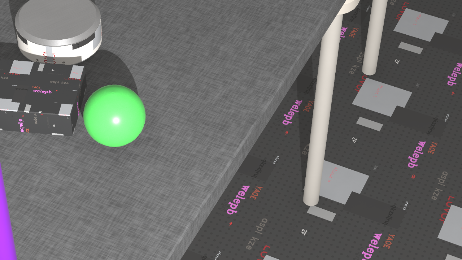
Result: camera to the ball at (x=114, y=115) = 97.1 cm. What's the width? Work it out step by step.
Depth = 97.1 cm, as given
Endpoints: (86, 128), (142, 102)
Size in the image = sqrt((142 - 86)^2 + (128 - 102)^2) = 62 px
Focal length ≈ 1080 px
Physical size = depth * size in the image / focal length = 97.1 * 62 / 1080 = 5.6 cm
